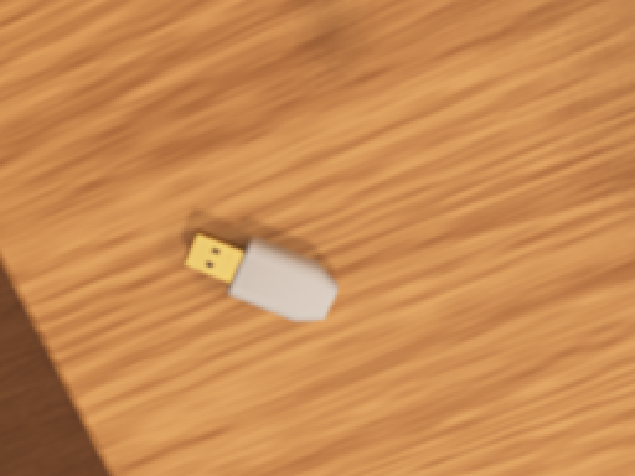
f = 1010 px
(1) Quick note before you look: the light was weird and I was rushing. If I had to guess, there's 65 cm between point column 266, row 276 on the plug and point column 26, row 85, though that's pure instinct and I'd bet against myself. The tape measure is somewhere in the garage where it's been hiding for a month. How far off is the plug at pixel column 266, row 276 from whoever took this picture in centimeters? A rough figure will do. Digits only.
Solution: 23
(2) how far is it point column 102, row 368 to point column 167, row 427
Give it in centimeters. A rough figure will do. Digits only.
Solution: 2
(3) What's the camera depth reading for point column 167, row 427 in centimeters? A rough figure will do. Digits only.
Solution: 25
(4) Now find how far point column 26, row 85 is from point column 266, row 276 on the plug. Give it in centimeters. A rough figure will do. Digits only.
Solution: 7
